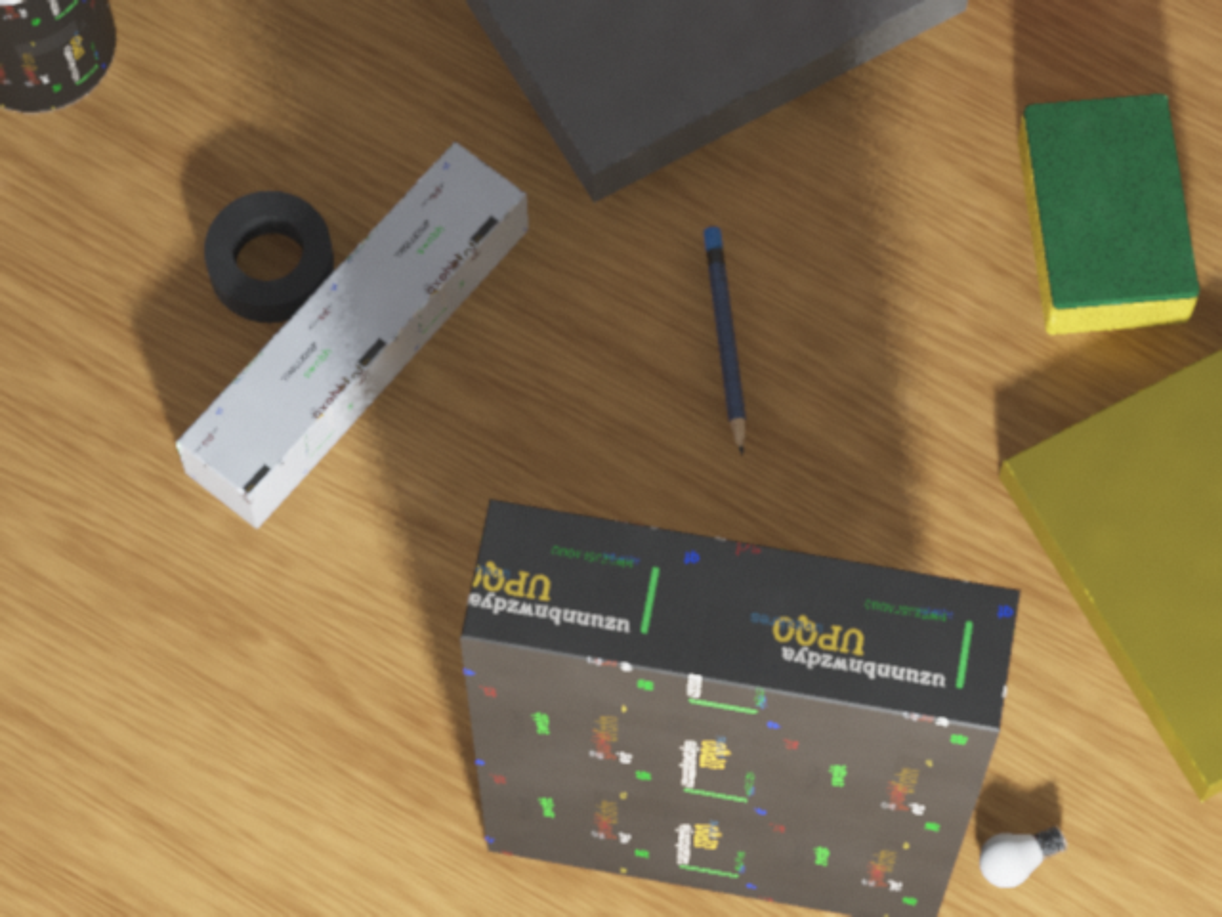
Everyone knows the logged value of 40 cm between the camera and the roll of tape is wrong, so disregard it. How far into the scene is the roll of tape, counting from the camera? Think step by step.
True size ~ 5.8 cm
Endpoints: (220, 211), (311, 295)
Size in pixels = sqrt((311 - 220)**2 + (295 - 211)**2) = 124 px
Focal length ~ 3500 px
Distance from the camera = focal length * true size / size in pixels = 3500 * 5.8 / 124 = 163.7 cm
